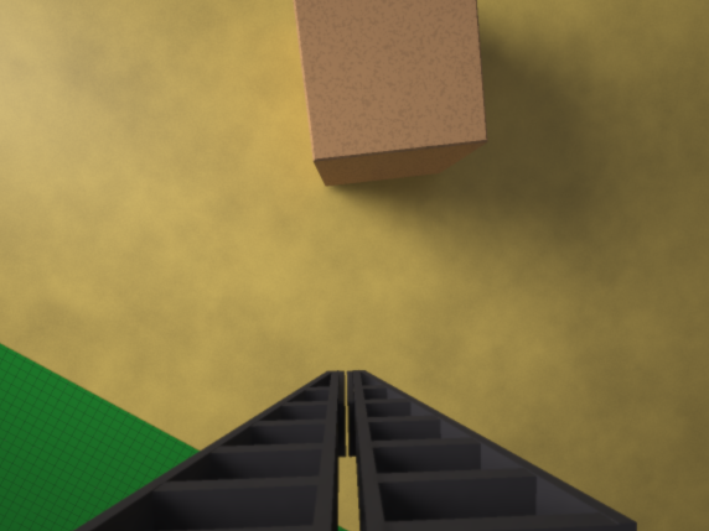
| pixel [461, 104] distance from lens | 14 centimetres |
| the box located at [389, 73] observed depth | 14 centimetres |
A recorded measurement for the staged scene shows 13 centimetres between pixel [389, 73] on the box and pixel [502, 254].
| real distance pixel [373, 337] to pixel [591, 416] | 15 centimetres |
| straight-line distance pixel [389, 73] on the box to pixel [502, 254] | 13 centimetres |
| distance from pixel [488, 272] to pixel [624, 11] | 16 centimetres |
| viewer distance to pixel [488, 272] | 23 centimetres |
